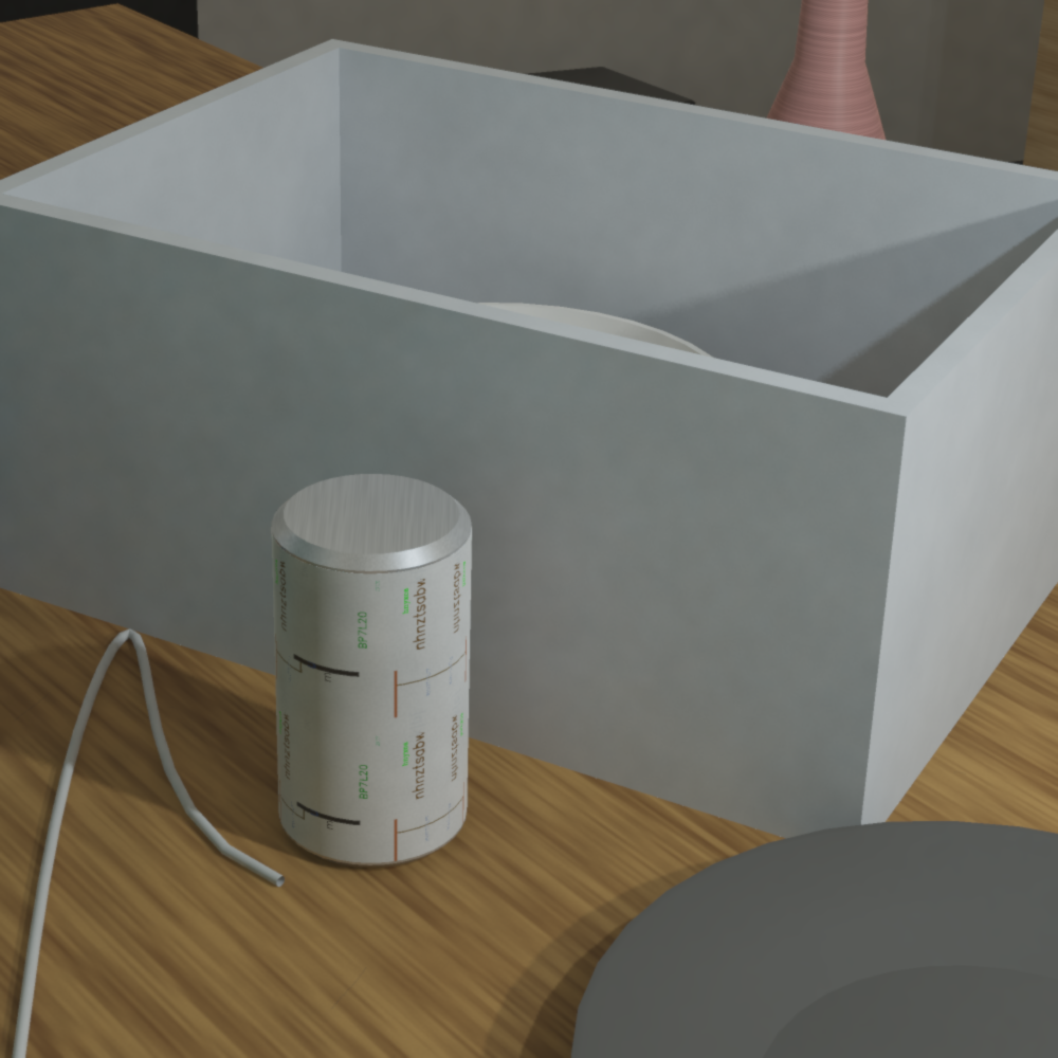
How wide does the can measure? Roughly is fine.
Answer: 6 cm
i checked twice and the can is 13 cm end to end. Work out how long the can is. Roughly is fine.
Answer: 13 cm
